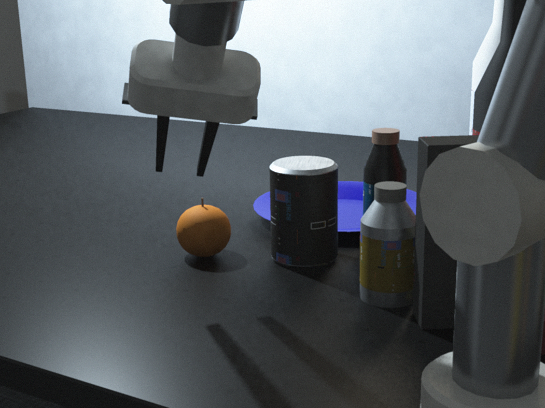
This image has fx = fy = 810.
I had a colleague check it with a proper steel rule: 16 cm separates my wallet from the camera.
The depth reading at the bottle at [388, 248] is 75 cm.
